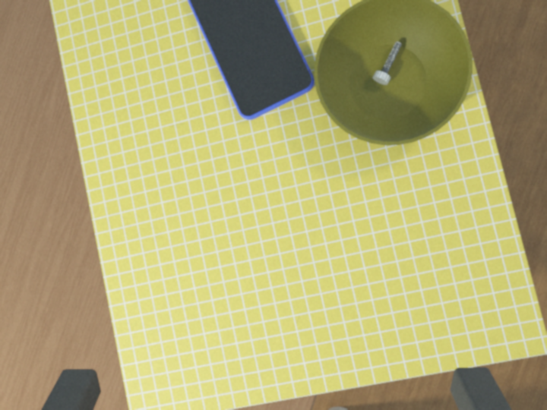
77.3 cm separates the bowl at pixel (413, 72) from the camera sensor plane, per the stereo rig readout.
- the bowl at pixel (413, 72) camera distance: 77.3 cm
